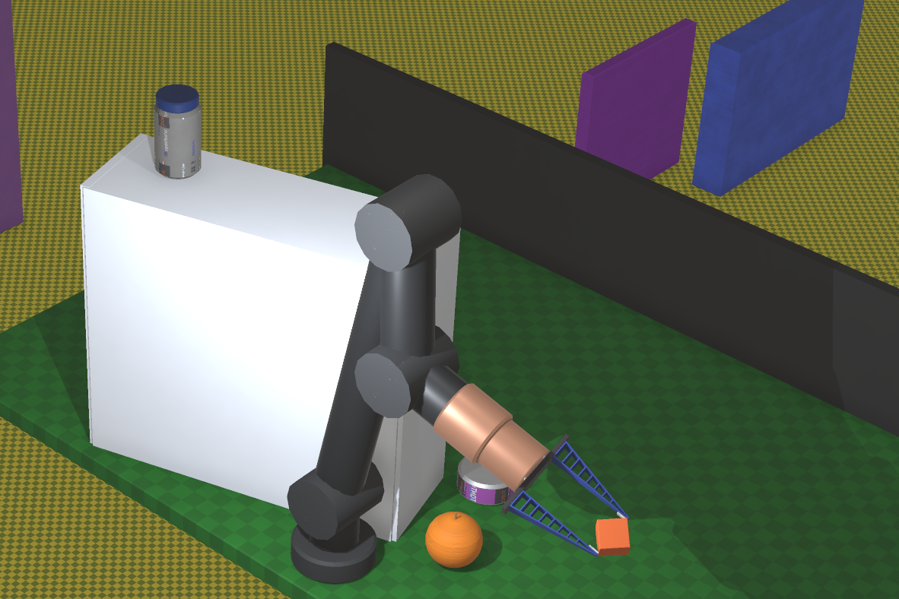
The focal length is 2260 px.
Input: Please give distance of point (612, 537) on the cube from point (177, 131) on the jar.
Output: around 0.78 m
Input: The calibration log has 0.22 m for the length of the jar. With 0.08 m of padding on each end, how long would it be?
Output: 0.38 m
